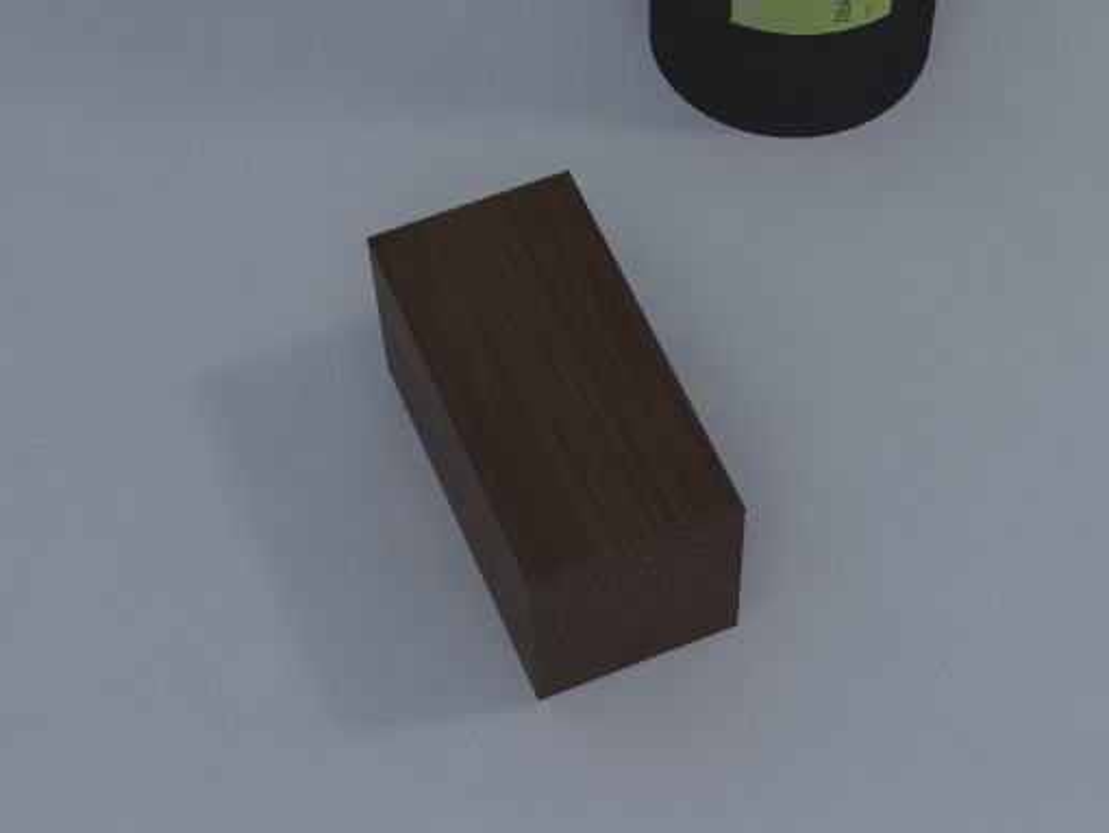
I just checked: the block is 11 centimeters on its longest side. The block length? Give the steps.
Real size ≈ 11.0 cm (given)
No estimate is needed, so the answer is 11.0 cm.
